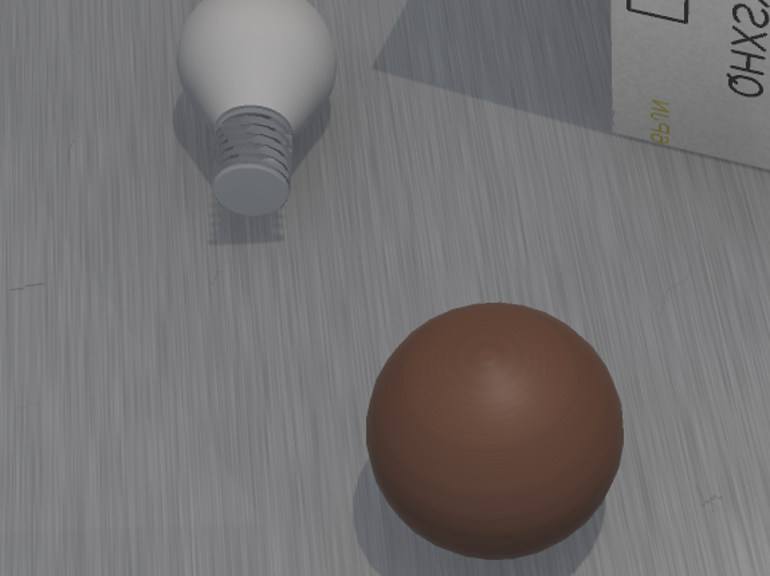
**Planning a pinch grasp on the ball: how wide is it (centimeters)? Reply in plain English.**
The span of the ball from edge to edge is 3.3 centimetres.

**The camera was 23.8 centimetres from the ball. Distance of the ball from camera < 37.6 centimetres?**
yes

